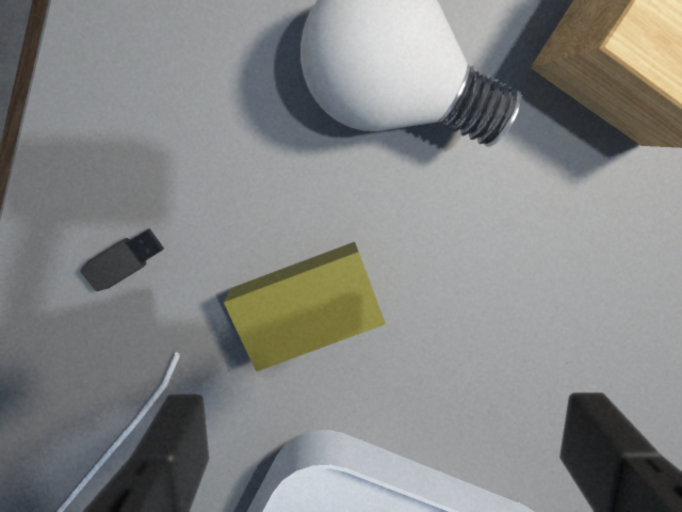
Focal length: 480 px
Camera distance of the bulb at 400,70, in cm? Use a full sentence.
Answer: The range from the camera to the bulb at 400,70 is 16.7cm.
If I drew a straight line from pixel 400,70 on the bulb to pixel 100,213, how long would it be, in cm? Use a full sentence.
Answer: Taking depth into account, pixel 400,70 on the bulb and pixel 100,213 are 15.6cm apart.
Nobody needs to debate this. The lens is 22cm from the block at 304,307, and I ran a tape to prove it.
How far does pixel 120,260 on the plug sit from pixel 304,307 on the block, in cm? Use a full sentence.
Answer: A straight line from pixel 304,307 on the block to pixel 120,260 on the plug would be 8.8cm long.
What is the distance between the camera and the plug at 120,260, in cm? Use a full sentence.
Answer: Measured from the camera, the plug at 120,260 is 22.2cm away.
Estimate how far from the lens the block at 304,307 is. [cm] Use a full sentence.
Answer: The depth of the block at 304,307 is 22cm.
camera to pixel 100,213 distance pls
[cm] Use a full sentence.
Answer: The distance from the camera to pixel 100,213 is 22.4cm.
